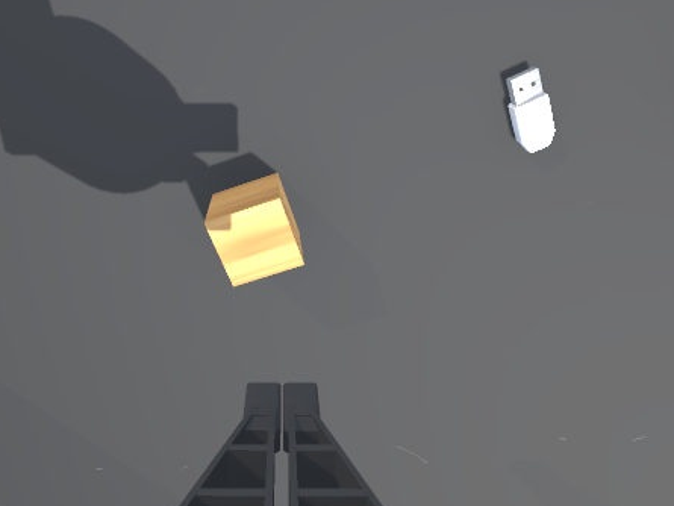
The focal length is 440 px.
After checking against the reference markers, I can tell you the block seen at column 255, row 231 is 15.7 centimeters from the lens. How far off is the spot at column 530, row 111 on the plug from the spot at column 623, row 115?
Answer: 4.4 centimeters
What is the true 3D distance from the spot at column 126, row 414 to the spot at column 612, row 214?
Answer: 25.4 centimeters
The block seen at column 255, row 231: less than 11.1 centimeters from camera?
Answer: nope
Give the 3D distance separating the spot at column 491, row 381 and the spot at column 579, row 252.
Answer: 8.1 centimeters
